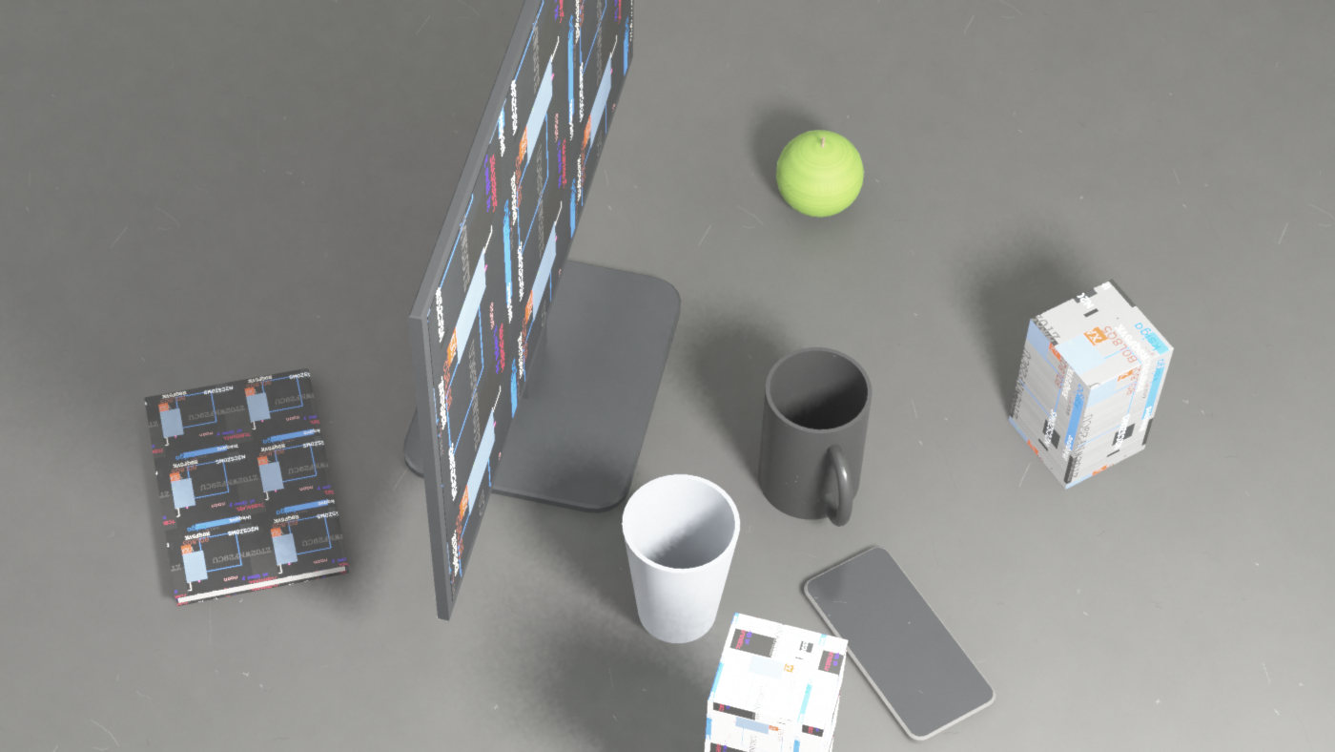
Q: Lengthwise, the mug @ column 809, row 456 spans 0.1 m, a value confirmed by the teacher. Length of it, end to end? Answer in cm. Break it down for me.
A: Actual size = 10.0 cm (given)
No estimate is needed, so the answer is 10.0 cm.
